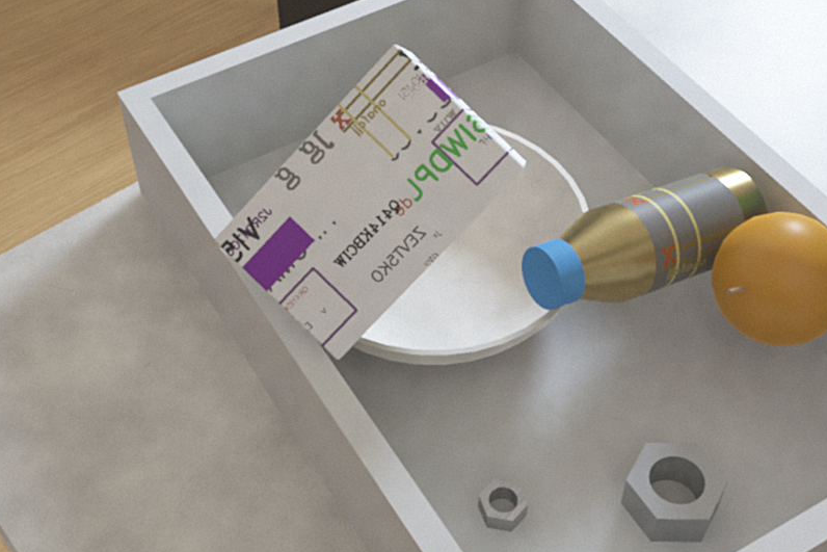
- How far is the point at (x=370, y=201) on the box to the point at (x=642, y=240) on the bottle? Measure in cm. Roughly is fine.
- 13 centimetres
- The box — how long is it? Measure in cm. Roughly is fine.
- 12 centimetres
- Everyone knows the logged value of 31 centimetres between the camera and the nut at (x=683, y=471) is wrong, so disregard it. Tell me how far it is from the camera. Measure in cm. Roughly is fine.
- 57 centimetres
